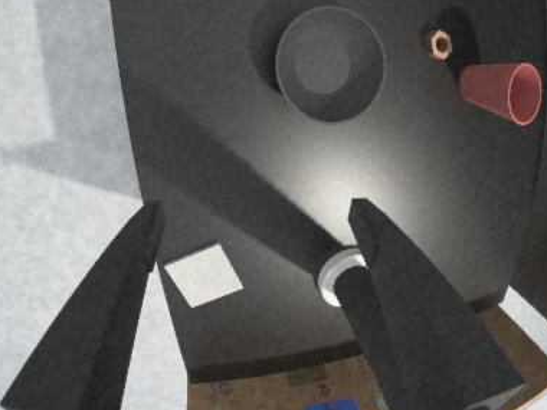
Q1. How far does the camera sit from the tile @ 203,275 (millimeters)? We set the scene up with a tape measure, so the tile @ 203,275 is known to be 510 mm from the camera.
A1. 510 mm

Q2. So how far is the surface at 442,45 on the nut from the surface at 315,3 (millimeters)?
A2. 209 mm

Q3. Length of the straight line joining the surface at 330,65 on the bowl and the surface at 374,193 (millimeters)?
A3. 208 mm

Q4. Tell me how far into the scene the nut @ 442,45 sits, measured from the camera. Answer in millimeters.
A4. 440 mm

